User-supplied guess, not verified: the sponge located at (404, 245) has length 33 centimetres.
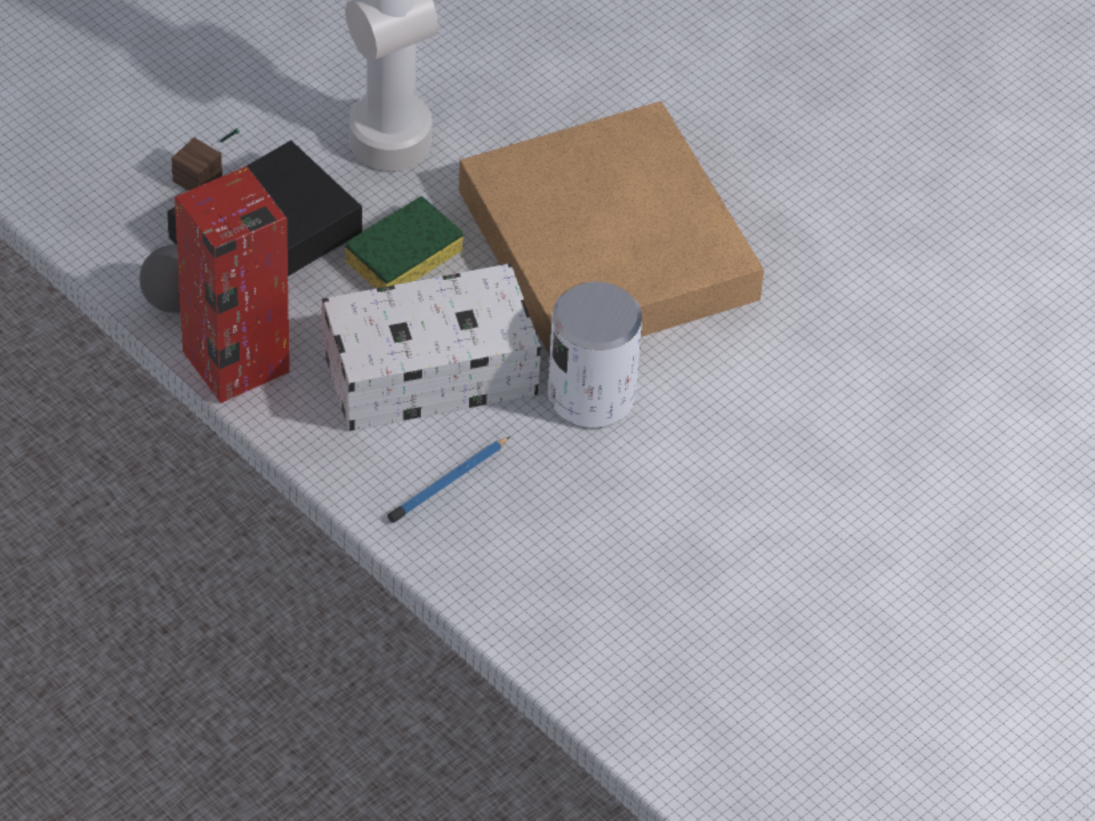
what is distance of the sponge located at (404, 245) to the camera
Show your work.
Actual span ≈ 9.2 cm
Opposite edges: (360, 273), (447, 219)
Span in the image = √((447 - 360)² + (273 - 219)²) = 102 px
Focal length ≈ 3940 px
Depth = focal length × actual span / span in the image = 3940 × 9.2 / 102 = 355.4 cm
